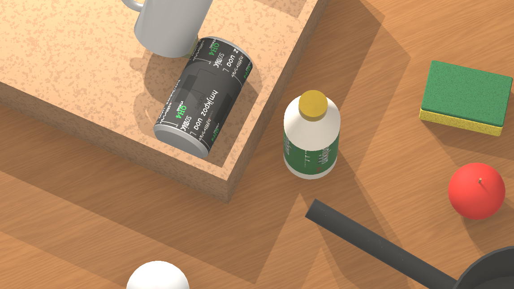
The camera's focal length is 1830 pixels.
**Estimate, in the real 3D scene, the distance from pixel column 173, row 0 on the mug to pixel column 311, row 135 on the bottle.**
approx. 0.21 meters

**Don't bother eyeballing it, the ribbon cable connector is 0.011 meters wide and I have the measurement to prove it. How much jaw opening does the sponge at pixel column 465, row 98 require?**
approx. 0.09 meters

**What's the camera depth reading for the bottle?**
approx. 1.9 meters

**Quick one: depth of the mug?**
approx. 1.95 meters

